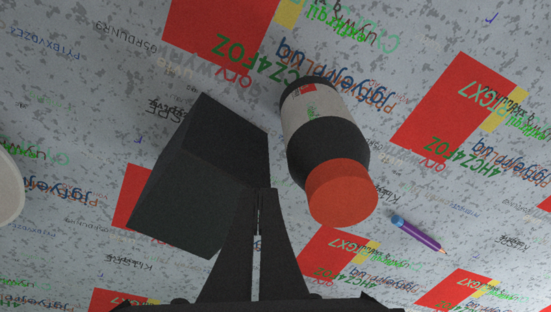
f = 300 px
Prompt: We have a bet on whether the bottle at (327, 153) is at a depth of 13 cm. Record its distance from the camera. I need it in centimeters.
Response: 13.6

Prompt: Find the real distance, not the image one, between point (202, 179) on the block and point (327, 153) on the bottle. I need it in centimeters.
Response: 6.5

